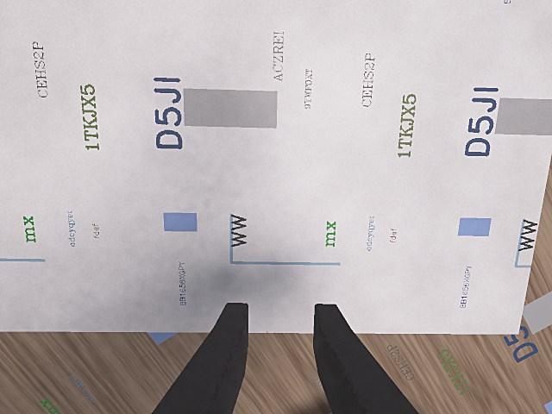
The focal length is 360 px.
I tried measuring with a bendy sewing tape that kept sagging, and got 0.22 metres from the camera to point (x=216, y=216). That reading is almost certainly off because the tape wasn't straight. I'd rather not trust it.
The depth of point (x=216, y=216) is 0.188 metres.
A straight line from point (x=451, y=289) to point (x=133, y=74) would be 0.198 metres long.
